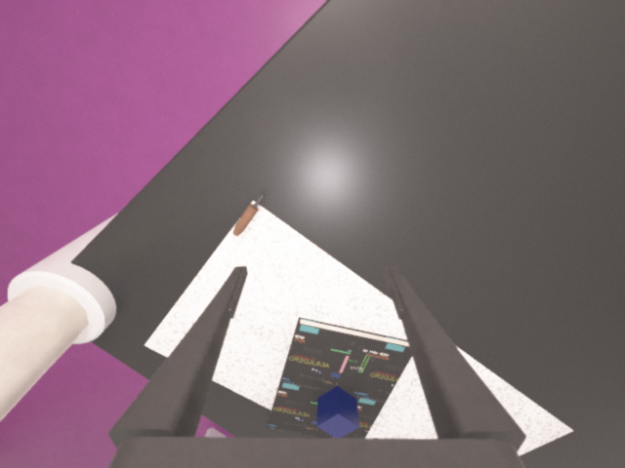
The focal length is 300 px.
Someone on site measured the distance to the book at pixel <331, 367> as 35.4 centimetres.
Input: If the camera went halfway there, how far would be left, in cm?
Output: 17.7 centimetres
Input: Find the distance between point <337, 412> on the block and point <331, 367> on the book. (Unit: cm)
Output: 4.8 centimetres
